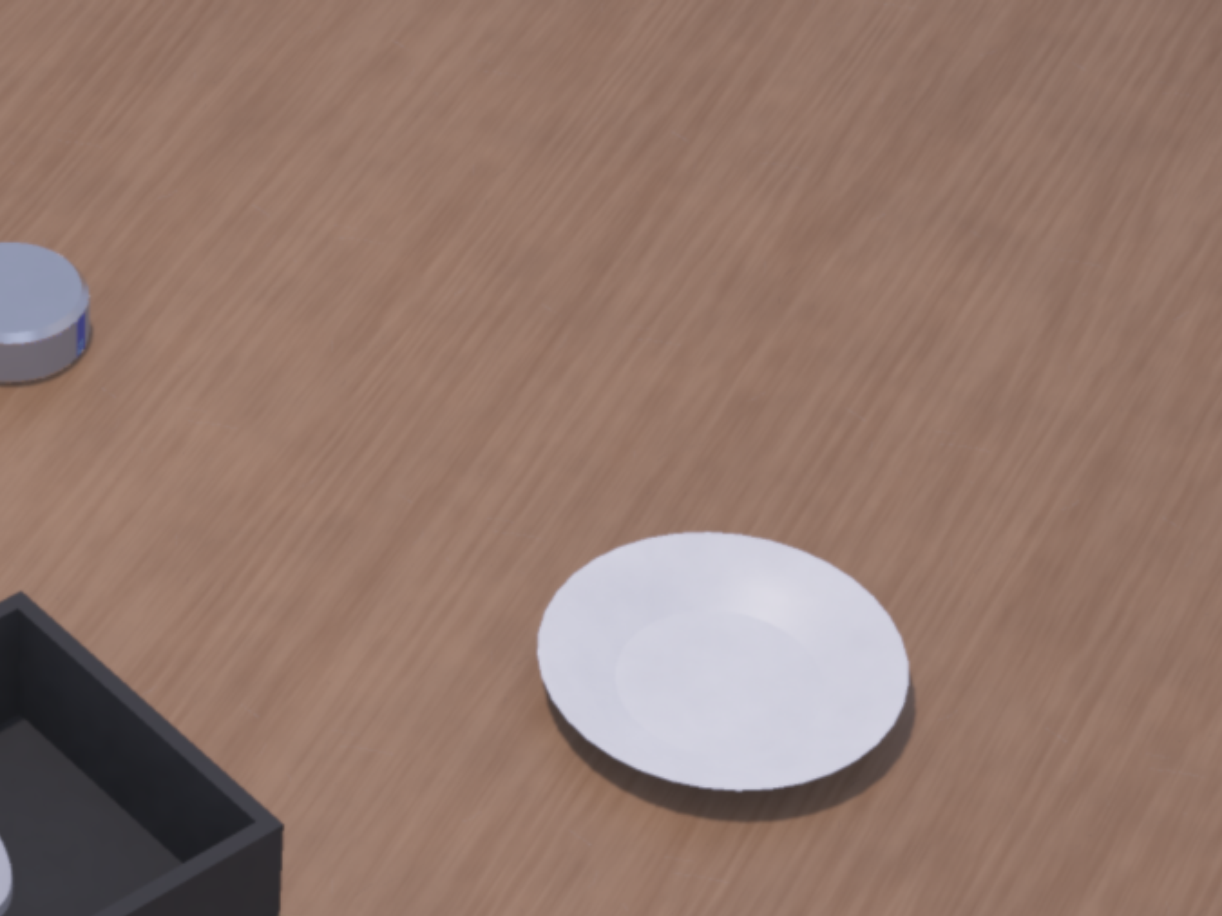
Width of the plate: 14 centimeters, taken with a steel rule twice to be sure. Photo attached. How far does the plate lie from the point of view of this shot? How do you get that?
Real size = 14.0 cm (as stated)
Edge pixels: (540, 660), (906, 660)
Apparent size = 906 - 540 = 366 px
Focal length: about 4390 px
Distance from the camera = focal length * real size / apparent size = 4390 * 14.0 / 366 = 167.9 cm
